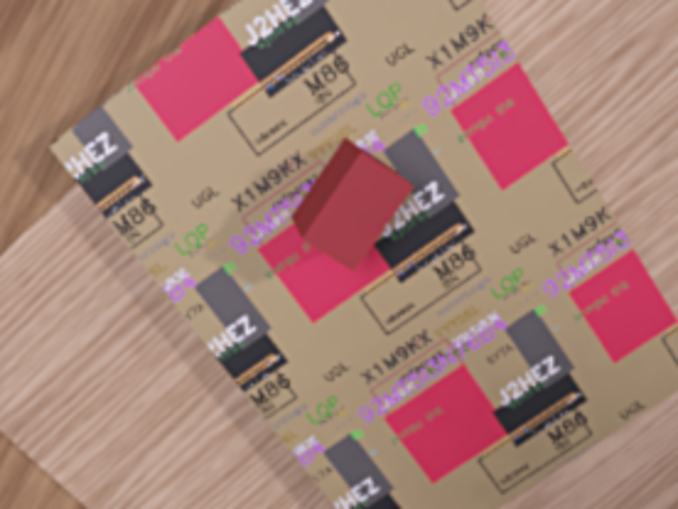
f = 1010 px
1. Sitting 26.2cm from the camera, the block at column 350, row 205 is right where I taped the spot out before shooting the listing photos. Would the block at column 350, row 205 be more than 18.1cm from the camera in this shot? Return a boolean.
True
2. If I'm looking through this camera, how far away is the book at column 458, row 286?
30.1cm.
